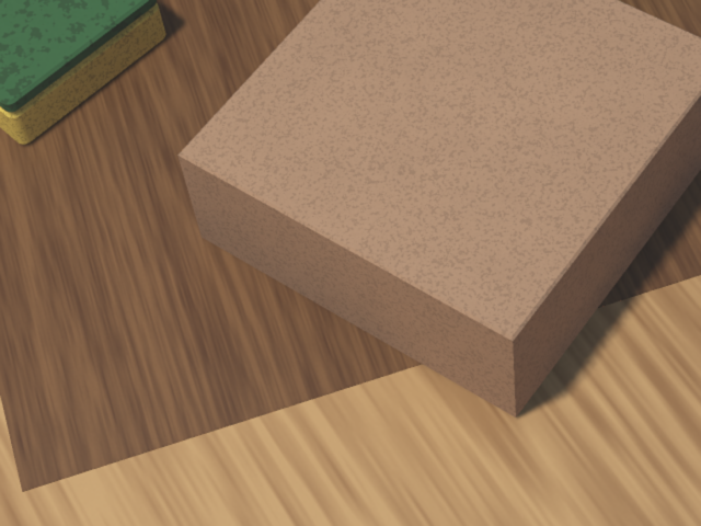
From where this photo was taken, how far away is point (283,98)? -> Somewhere near 54.4 cm.
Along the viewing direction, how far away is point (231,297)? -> Roughly 56.1 cm from the viewpoint.
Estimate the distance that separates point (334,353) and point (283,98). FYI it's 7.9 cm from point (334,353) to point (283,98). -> Straight line: 7.9 cm.
